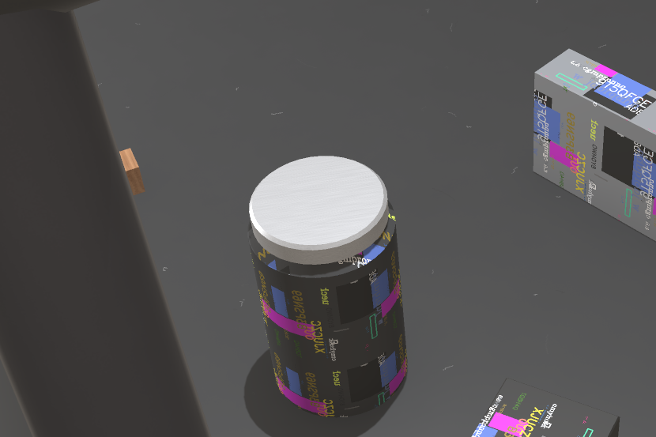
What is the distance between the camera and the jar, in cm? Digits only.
74.5
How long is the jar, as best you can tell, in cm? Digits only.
16.2
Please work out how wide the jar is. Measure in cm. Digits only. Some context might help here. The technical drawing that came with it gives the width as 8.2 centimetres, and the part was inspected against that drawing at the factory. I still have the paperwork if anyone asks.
8.2
